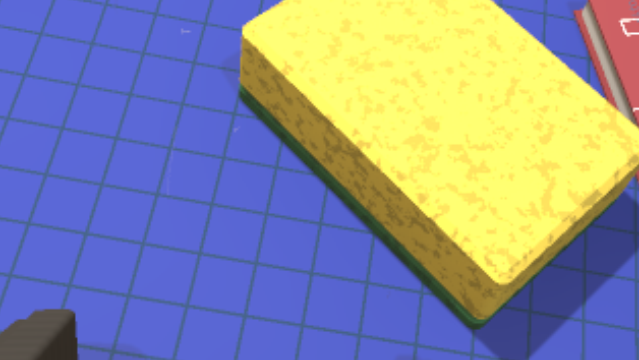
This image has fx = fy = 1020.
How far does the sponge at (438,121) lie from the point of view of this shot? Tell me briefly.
Depth: 9.5 inches.
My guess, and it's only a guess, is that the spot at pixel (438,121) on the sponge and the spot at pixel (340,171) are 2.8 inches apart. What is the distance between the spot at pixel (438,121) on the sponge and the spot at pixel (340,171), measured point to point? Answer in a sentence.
That's roughly 1.1 inches.
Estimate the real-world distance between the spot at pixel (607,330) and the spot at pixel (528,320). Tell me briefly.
0.8 inches
